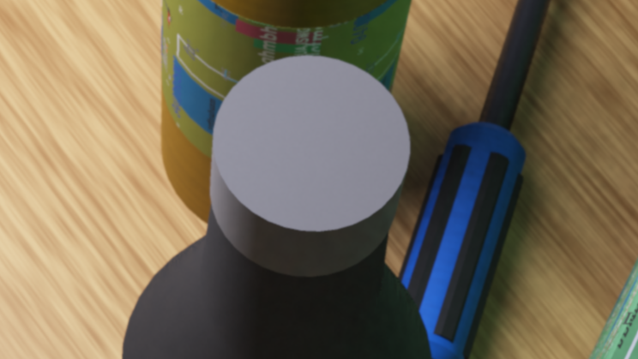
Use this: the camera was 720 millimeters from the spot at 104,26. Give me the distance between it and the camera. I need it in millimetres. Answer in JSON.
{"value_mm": 720}
